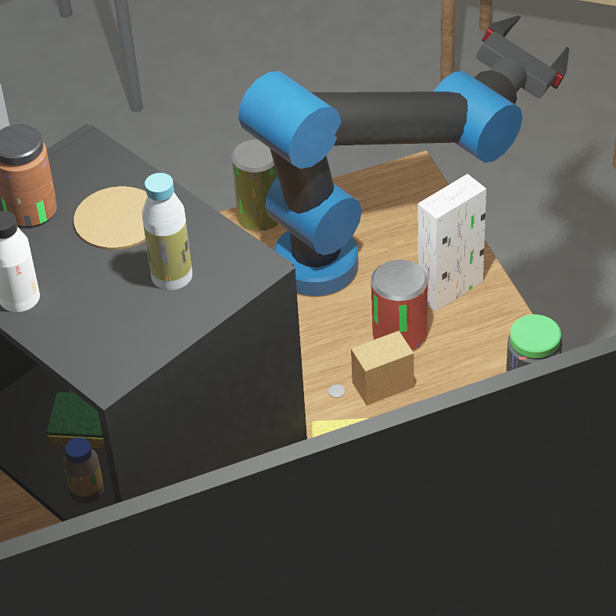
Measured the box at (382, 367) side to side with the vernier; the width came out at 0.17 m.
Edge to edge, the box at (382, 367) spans 0.17 m.
